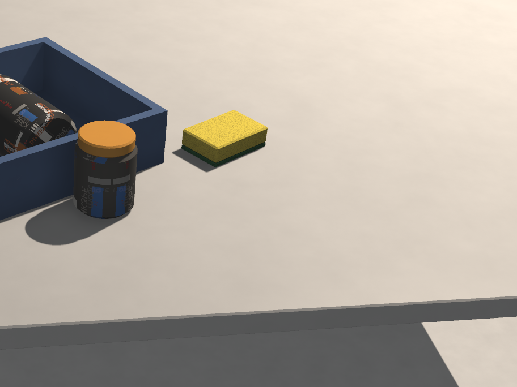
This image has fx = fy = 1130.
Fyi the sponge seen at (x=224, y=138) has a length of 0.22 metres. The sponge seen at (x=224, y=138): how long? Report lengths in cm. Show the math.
True span ≈ 22.0 cm (given)
No estimate is needed, so the answer is 22.0 cm.
